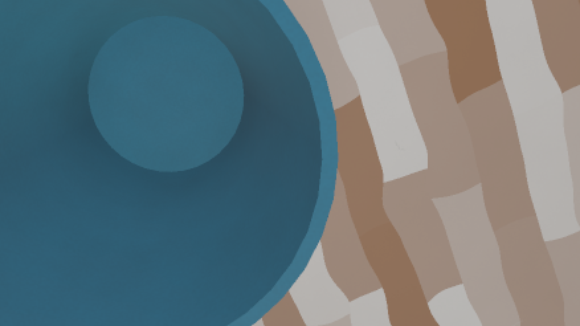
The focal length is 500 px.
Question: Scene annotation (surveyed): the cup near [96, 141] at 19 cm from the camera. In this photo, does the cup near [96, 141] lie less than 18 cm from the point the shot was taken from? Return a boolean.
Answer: false

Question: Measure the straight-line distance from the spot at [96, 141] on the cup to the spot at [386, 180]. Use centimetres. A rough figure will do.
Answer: Going straight from the spot at [96, 141] on the cup to the spot at [386, 180] covers 12 cm.

